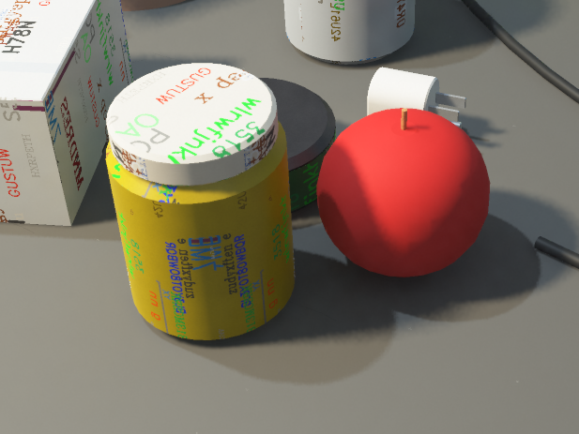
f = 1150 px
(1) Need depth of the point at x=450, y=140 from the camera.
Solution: Looks like 508 mm.
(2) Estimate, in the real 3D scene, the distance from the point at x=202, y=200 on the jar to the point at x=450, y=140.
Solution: My estimate is 121 mm.
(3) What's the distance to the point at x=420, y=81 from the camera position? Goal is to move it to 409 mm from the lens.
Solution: 602 mm.
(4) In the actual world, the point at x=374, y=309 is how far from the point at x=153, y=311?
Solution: Roughly 101 mm in a straight line.
